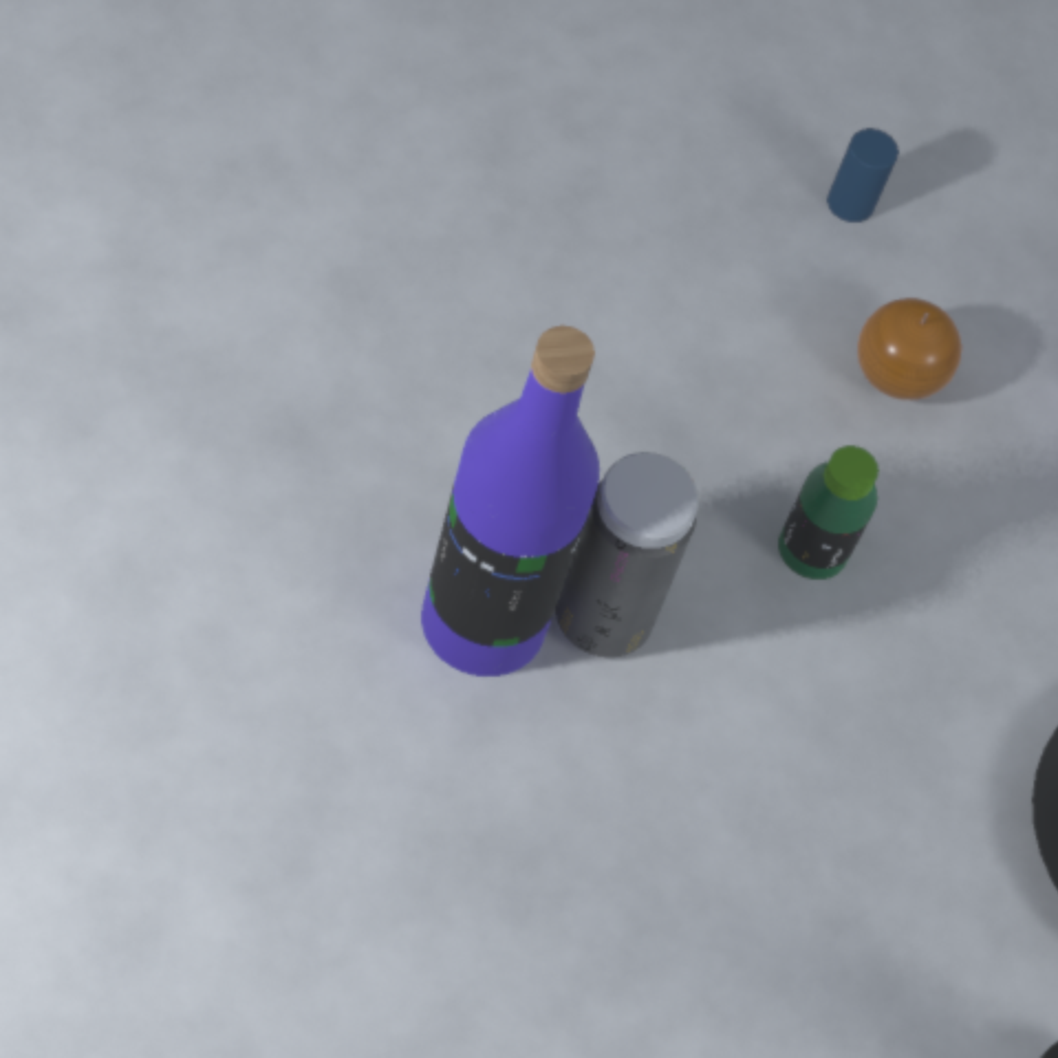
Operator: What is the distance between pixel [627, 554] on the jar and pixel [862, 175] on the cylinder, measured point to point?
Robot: around 0.39m
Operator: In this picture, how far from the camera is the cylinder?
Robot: around 1.84m
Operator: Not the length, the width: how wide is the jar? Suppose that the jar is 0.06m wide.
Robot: 0.06m
